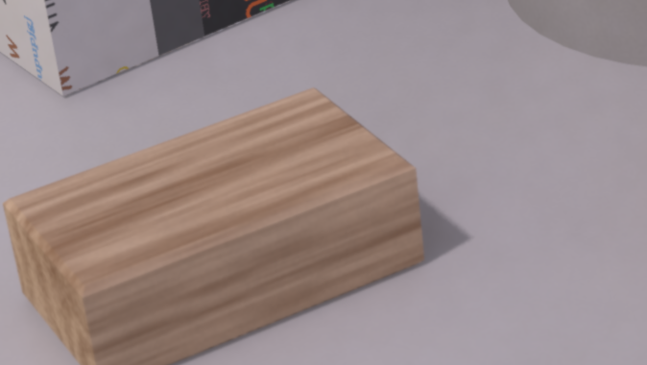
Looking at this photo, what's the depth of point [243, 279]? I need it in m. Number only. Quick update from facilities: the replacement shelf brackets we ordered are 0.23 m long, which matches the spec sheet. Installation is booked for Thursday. 0.339
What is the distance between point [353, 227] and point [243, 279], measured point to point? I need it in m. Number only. 0.022
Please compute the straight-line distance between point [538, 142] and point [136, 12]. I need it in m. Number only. 0.093
